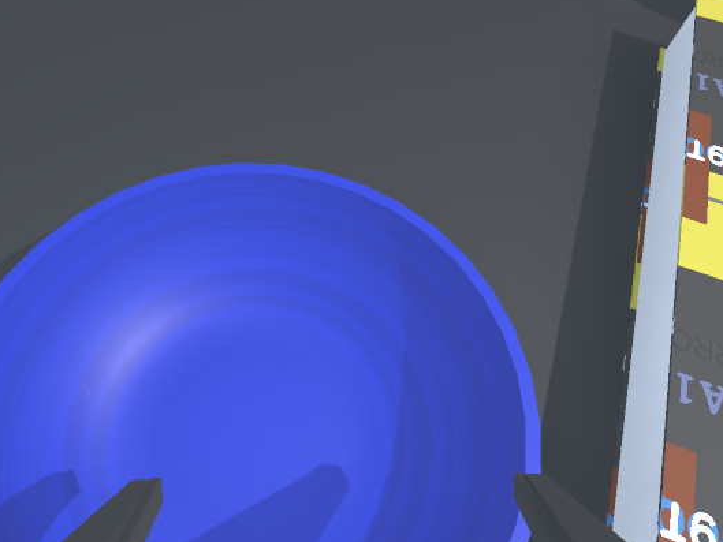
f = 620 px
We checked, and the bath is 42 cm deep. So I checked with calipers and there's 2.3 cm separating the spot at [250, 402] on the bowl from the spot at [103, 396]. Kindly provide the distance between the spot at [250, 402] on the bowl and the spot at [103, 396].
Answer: 2.3 cm
